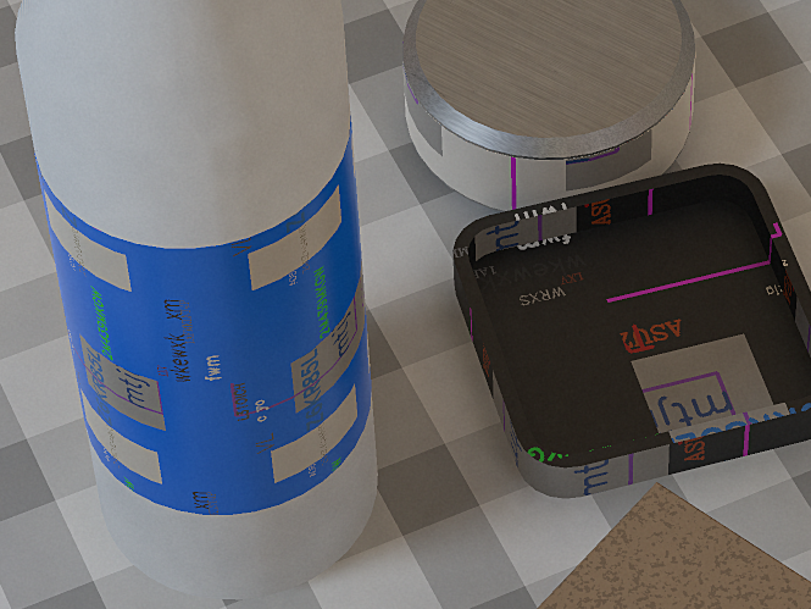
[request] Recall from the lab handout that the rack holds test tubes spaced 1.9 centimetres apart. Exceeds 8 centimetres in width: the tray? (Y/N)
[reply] Y
